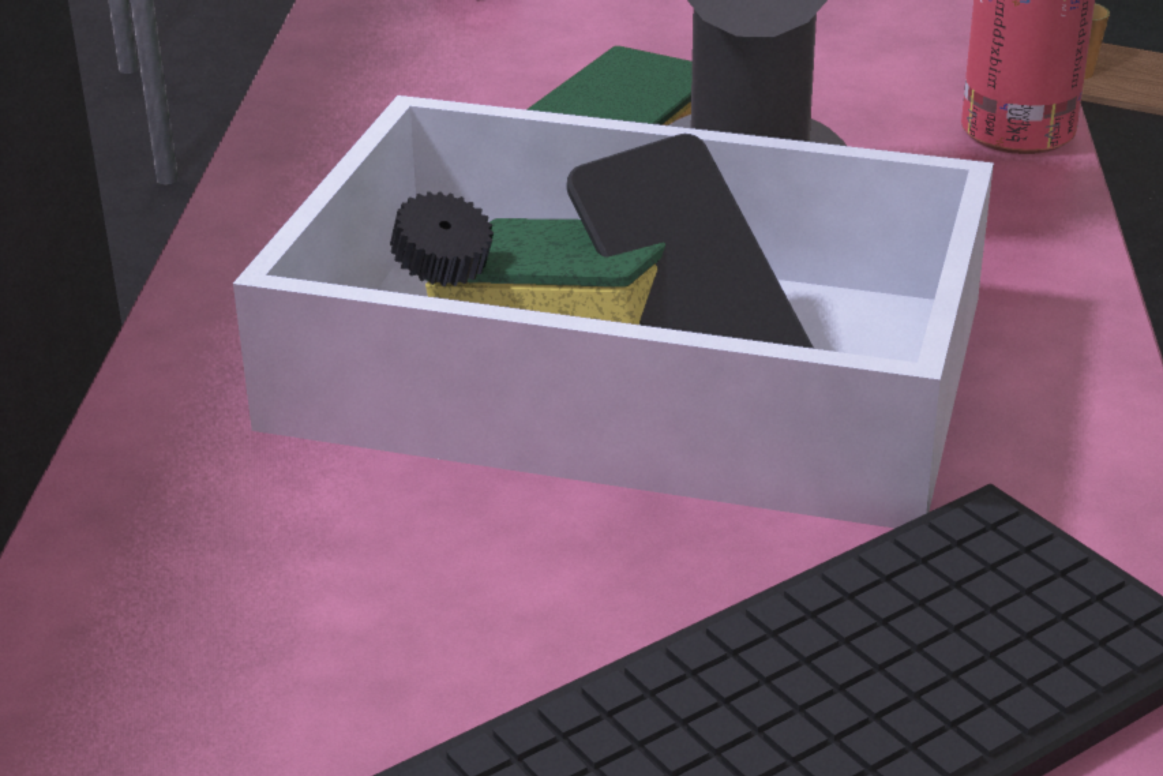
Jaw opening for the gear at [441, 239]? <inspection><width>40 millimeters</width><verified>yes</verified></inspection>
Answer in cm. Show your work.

Actual span = 4.0 cm (from the question)
So the width is 4.0 cm.
